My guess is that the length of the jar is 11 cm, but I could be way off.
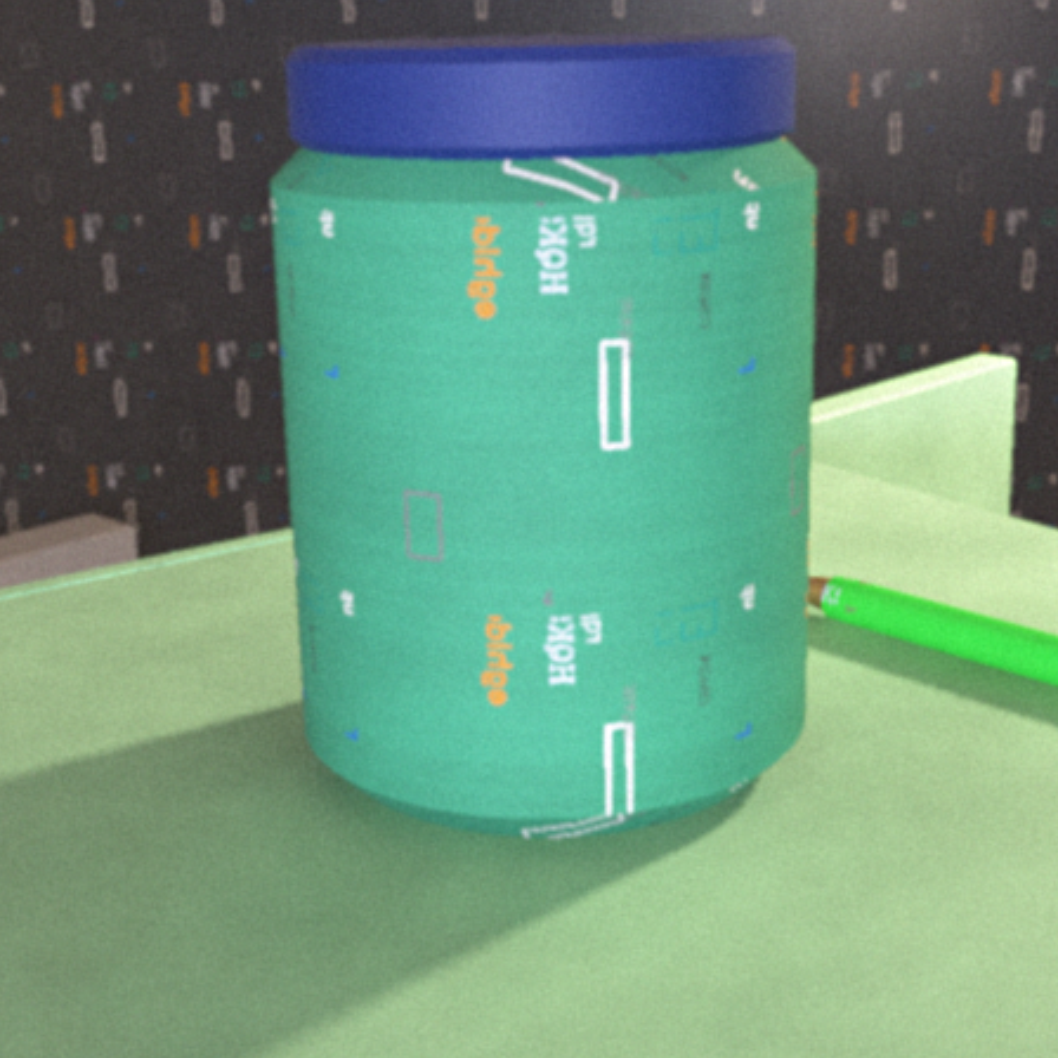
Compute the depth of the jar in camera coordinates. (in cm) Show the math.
Real size ≈ 11.4 cm
Edge pixels: (540, 35), (554, 834)
Size in the image = √((554 − 540)² + (834 − 35)²) = 799 px
Focal length ≈ 1740 px
Depth = focal length × real size / size in the image = 1740 × 11.4 / 799 = 24.8 cm
